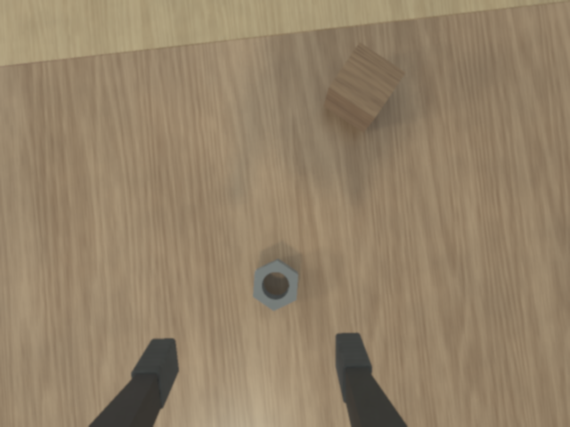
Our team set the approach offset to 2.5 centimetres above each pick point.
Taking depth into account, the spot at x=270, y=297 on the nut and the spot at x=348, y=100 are 12.1 centimetres apart.
